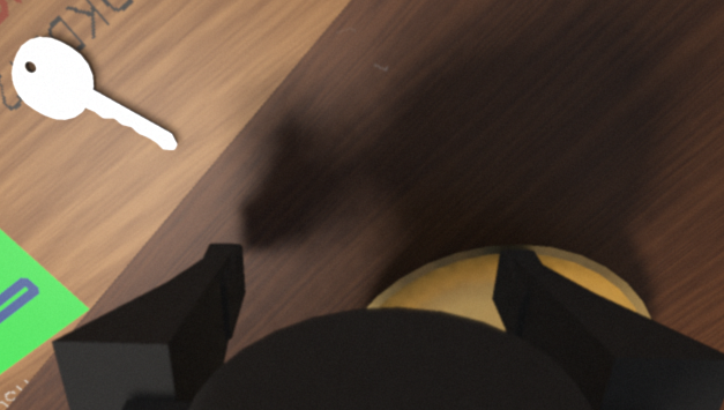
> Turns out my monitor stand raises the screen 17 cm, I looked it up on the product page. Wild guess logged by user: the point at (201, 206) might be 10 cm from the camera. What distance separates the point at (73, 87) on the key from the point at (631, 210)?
19.3 cm
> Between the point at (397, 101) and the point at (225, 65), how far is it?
5.6 cm
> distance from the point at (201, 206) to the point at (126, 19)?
6.5 cm
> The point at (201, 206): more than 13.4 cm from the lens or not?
yes
